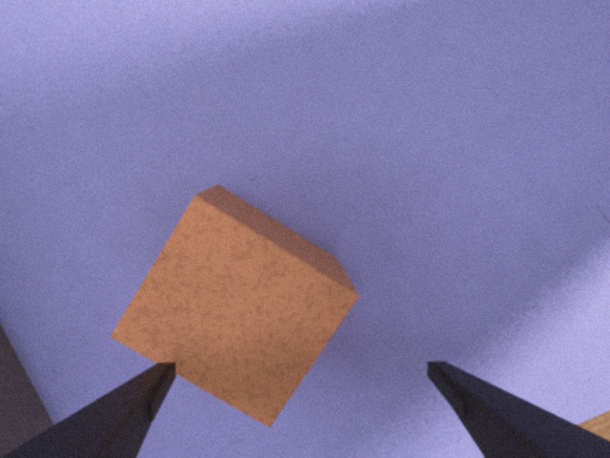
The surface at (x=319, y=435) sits 26.1 centimeters from the camera.
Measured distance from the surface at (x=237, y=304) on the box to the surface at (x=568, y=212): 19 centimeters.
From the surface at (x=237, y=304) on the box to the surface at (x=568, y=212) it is 19 centimeters.
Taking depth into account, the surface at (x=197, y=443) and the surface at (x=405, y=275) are 15.6 centimeters apart.
